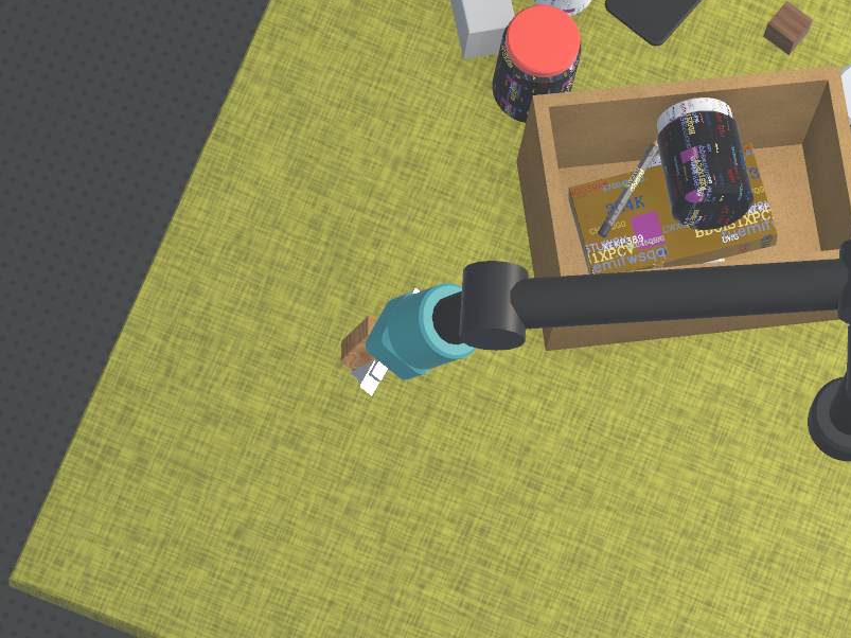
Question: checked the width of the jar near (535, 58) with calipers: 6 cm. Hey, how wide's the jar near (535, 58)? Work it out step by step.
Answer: Actual span ≈ 6.0 cm, as given
Answer: 6.0 cm
